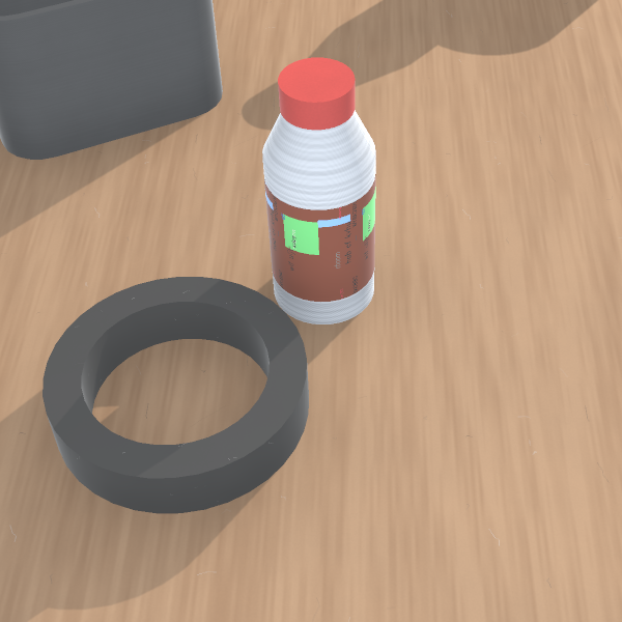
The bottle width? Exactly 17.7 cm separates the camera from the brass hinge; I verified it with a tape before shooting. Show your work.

Distance ≈ 44.8 cm
Opposite edges: (265, 190), (374, 190)
Size in pixels = 374 − 265 = 109 px
Focal length ≈ 1090 px
True size = distance × size in pixels / focal length = 44.8 × 109 / 1090 = 4.5 cm
